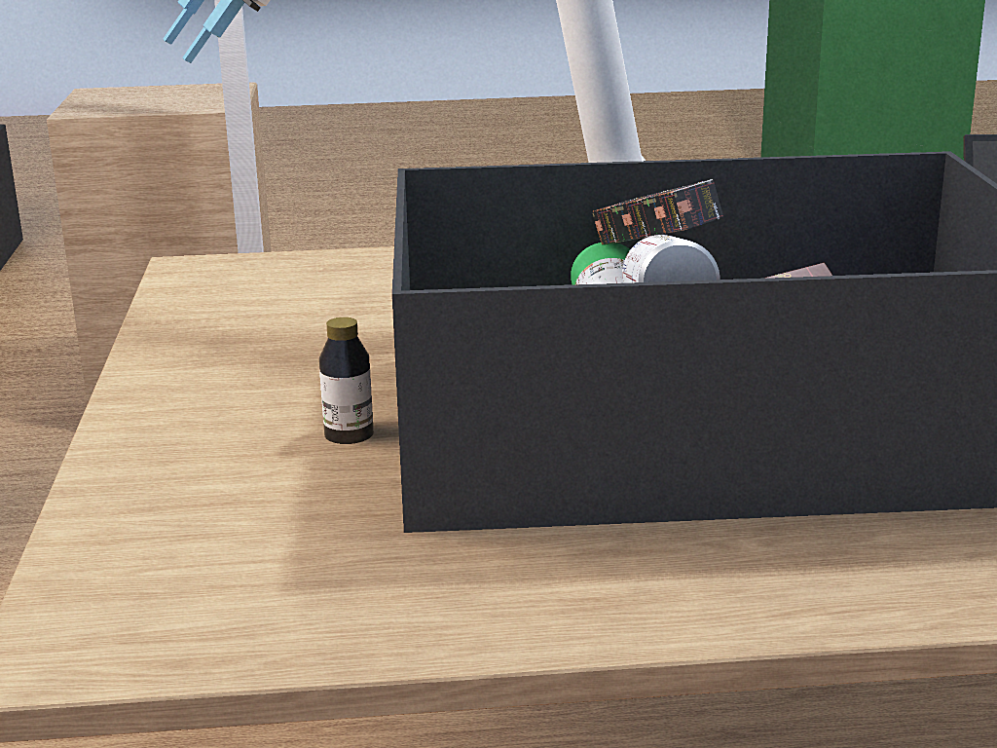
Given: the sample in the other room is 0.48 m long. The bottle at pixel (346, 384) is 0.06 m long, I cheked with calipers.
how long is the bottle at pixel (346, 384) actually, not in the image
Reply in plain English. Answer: 0.06 m end to end.
